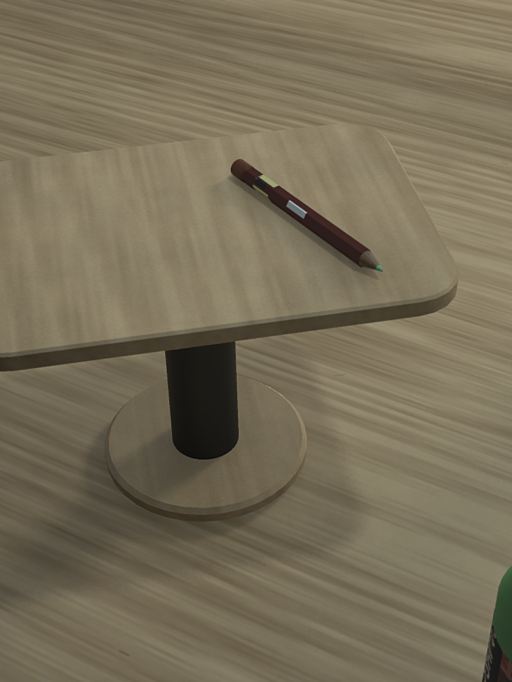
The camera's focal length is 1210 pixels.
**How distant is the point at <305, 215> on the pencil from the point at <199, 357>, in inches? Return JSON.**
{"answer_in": 2.9}

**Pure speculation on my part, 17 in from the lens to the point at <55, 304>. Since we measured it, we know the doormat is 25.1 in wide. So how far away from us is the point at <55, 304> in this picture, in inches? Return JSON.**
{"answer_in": 16.2}

